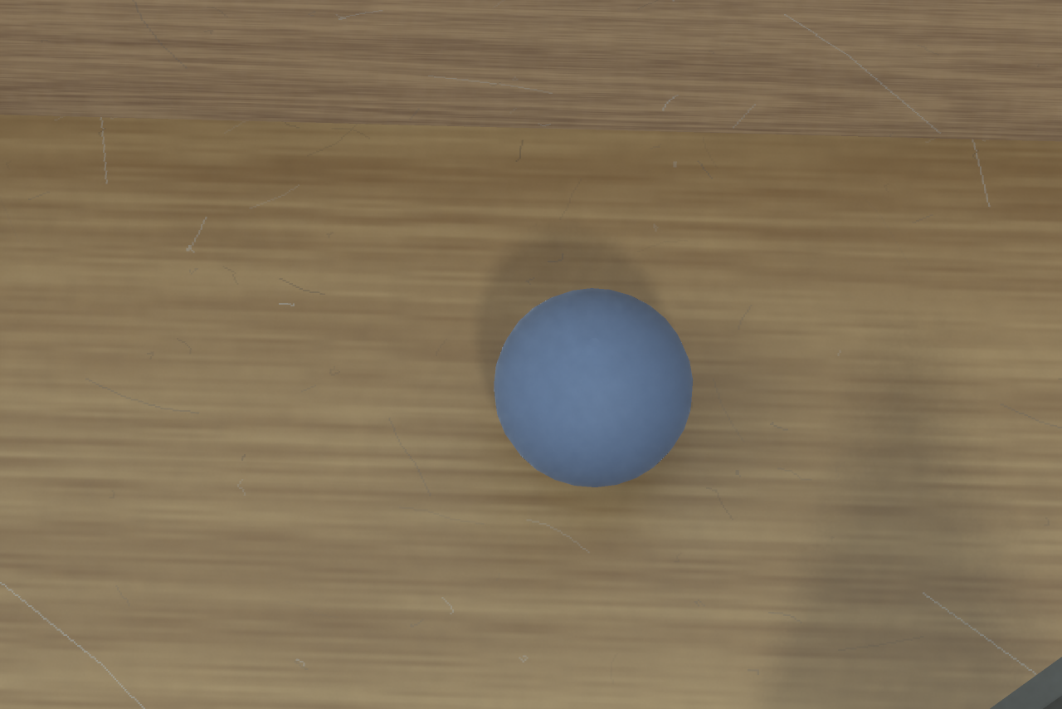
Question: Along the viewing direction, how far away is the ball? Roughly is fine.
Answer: 90 centimeters

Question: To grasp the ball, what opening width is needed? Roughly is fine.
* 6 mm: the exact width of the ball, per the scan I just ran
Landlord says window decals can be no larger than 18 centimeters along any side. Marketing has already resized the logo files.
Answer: Roughly 6 centimeters. The 6 mm figure must have the wrong number or unit.

